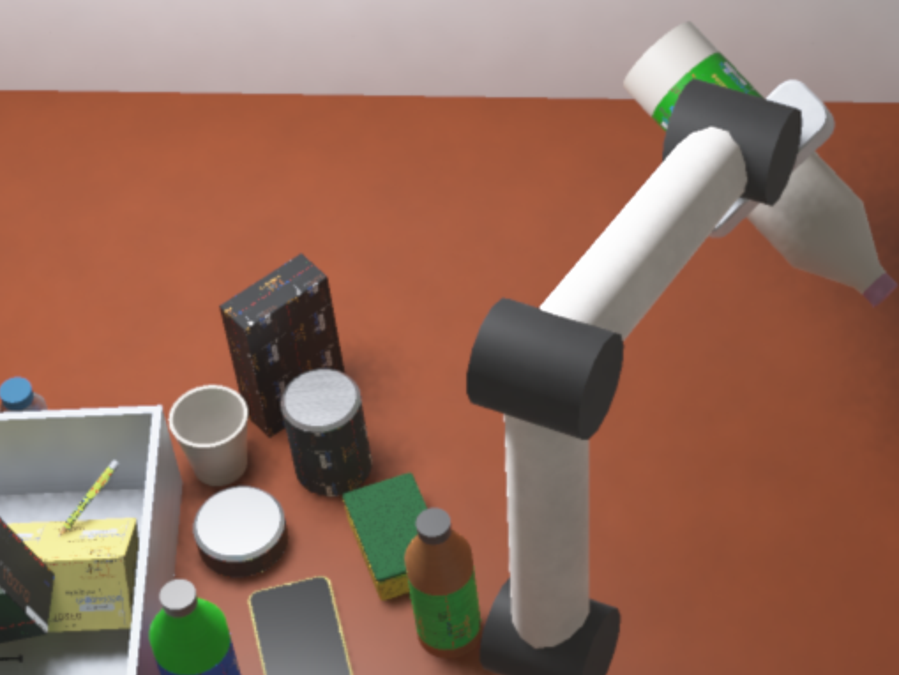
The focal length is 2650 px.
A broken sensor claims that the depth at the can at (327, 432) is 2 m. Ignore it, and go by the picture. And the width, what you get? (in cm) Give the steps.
Depth: about 246.6 cm
Edge pixels: (288, 441), (364, 425)
Apparent size = sqrt((364 - 288)^2 + (441 - 425)^2) = 78 px
Actual size = depth * apparent size / focal length = 246.6 * 78 / 2650 = 7.3 cm
